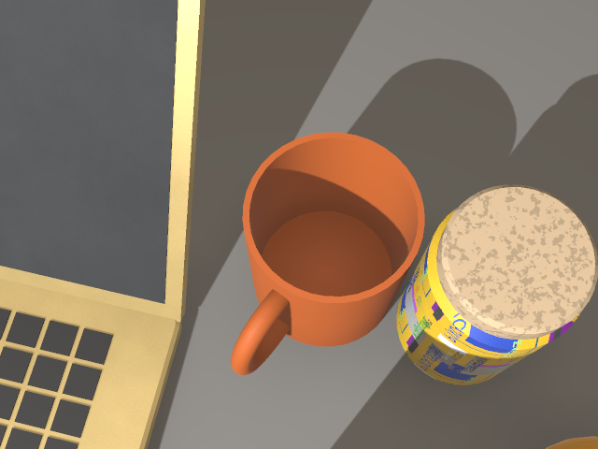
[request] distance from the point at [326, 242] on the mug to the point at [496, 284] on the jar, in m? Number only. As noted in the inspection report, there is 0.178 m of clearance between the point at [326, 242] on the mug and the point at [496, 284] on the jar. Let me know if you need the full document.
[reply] 0.178
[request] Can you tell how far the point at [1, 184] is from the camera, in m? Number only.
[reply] 0.447
